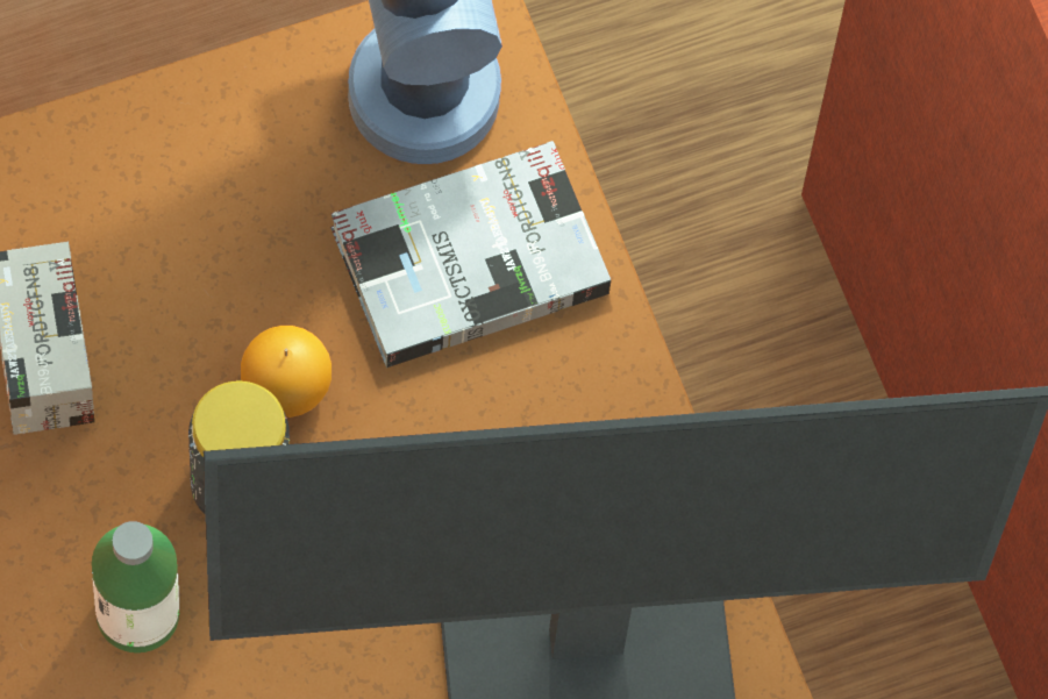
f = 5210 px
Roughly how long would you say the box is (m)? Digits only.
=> 0.14
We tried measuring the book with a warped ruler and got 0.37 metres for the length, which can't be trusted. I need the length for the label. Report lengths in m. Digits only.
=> 0.19
